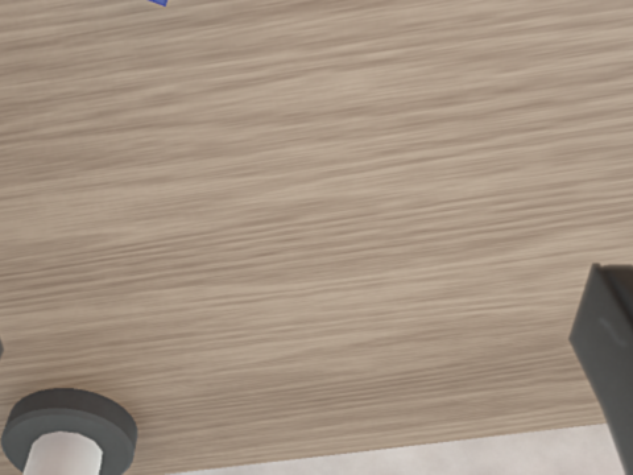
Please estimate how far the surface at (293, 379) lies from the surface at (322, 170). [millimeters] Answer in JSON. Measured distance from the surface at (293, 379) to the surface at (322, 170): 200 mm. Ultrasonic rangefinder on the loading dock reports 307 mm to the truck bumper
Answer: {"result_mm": 200}
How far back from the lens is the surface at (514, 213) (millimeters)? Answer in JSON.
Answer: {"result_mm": 466}
